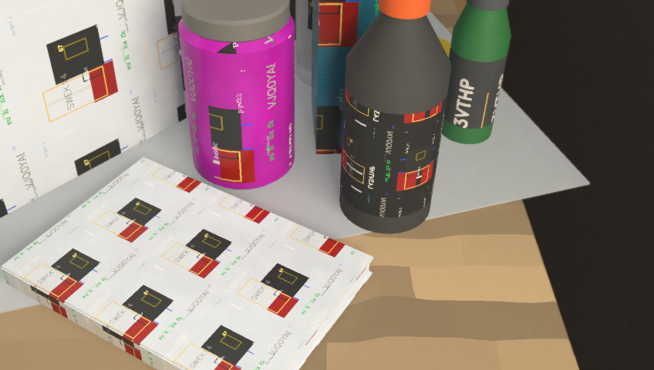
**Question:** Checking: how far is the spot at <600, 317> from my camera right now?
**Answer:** 98.4 cm

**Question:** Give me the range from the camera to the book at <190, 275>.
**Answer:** 45.9 cm

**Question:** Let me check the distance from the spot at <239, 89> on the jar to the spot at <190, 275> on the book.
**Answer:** 12.1 cm

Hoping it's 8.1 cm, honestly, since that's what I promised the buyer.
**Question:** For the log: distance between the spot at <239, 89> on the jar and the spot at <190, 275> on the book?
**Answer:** 12.1 cm

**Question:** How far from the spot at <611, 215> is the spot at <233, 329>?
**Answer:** 66.5 cm

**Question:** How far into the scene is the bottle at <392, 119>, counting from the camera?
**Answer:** 45.2 cm

